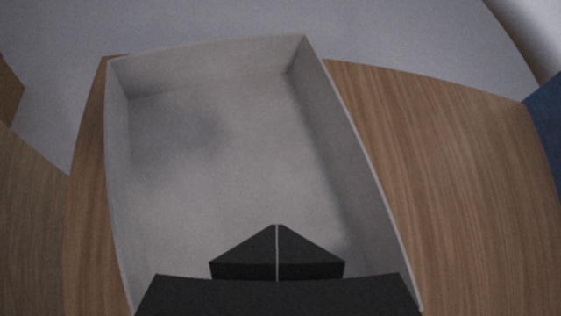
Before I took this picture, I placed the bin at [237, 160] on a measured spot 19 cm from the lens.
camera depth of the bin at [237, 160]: 19 cm
